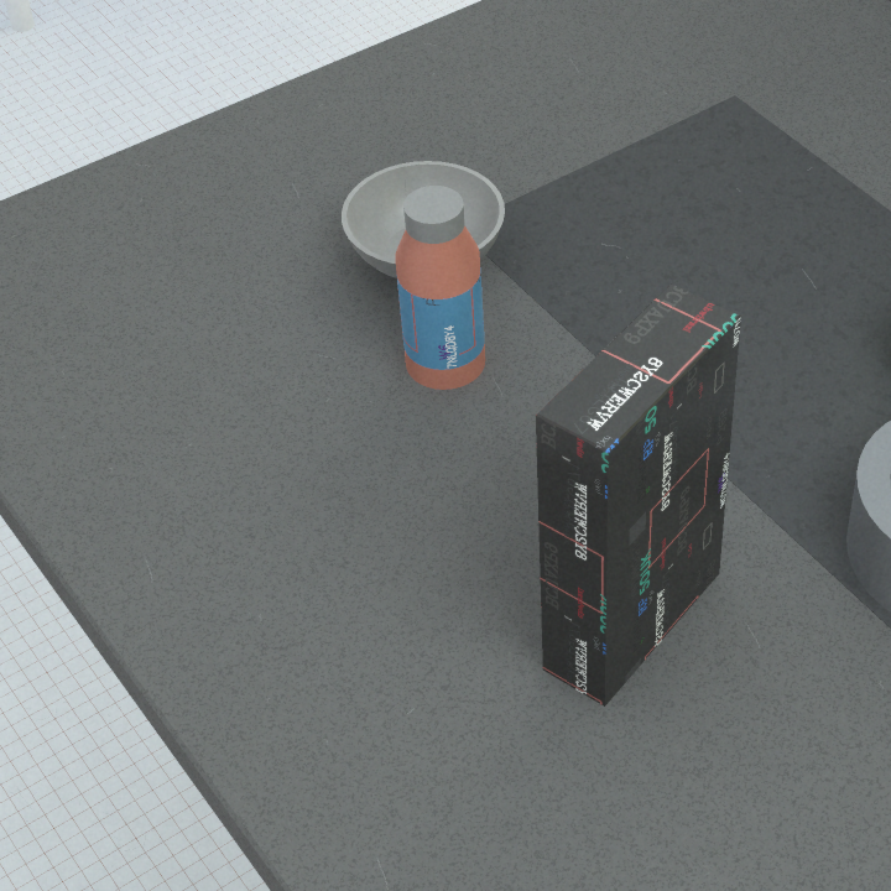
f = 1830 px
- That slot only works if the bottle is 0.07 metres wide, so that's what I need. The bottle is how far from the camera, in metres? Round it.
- 0.93 metres
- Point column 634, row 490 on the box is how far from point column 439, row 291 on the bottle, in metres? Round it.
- 0.22 metres
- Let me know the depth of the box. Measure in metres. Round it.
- 0.76 metres
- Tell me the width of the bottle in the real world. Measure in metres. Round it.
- 0.04 metres
